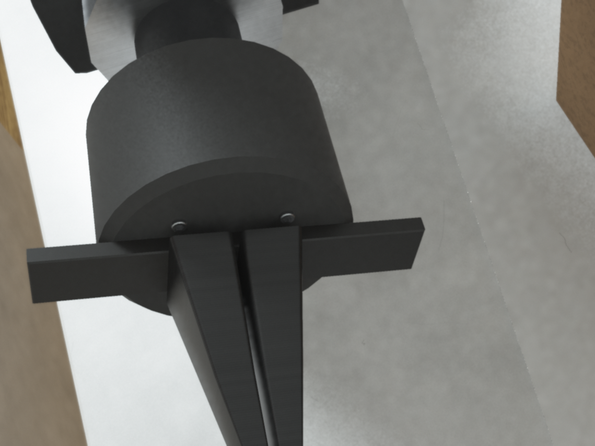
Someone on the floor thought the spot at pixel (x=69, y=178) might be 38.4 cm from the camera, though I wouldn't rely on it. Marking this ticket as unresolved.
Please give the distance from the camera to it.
53.5 cm
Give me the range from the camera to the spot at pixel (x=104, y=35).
38.6 cm
